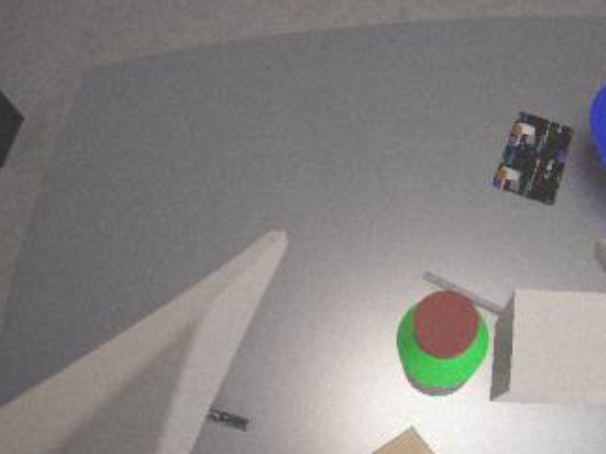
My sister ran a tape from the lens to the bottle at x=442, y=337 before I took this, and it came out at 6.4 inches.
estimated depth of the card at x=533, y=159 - 11.6 inches
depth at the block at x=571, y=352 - 7 inches
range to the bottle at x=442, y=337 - 6.4 inches
